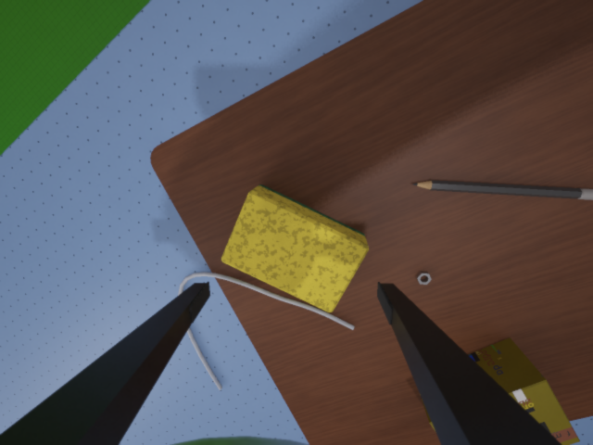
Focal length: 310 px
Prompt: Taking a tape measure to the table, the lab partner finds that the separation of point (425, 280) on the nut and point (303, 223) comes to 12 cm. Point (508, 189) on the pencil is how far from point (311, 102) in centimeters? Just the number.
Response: 16.1

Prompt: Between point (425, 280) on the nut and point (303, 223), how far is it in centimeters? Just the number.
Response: 12

